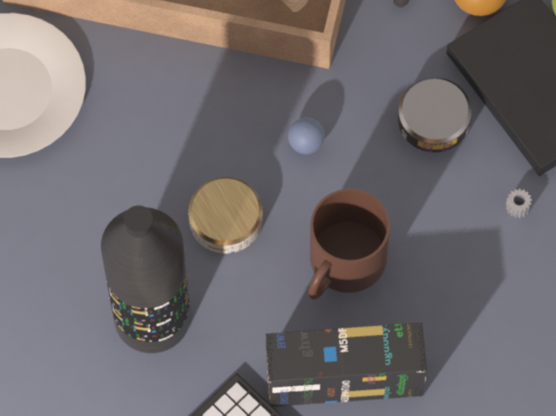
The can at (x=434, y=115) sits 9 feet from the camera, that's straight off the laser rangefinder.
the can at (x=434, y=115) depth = 9 feet.
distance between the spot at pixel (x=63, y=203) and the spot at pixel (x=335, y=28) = 1 foot.
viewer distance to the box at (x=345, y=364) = 9 feet.
